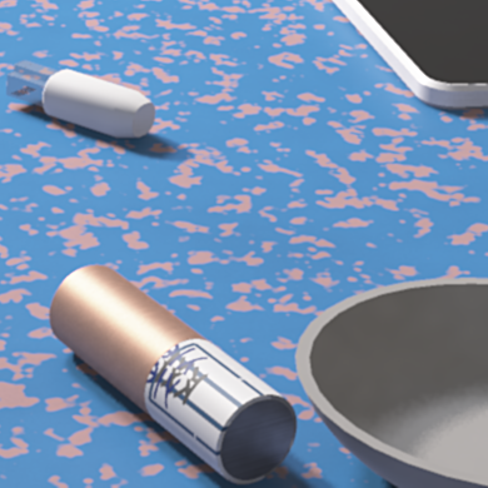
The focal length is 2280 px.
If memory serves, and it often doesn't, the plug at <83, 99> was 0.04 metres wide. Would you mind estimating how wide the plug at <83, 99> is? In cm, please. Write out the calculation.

Distance ≈ 66.3 cm
Edge pixels: (72, 121), (87, 77)
Apparent size = √((87 − 72)² + (121 − 77)²) = 46 px
Actual size = distance × apparent size / focal length = 66.3 × 46 / 2280 = 1.3 cm
